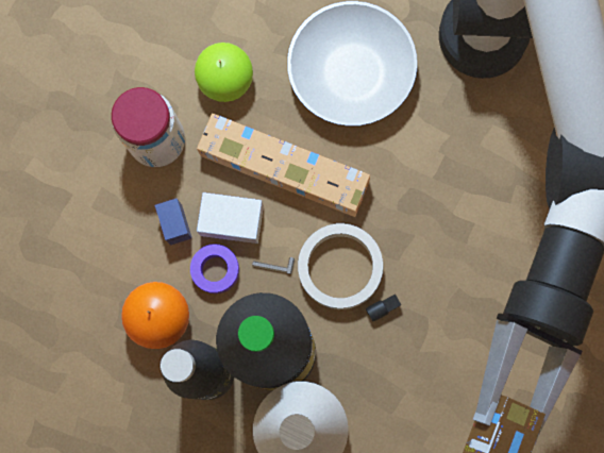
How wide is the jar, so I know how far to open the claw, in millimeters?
66

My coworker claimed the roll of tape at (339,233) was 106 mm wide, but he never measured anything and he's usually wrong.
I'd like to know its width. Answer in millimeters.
97

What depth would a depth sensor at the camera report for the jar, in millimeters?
1110

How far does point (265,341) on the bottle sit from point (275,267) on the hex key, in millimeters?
323

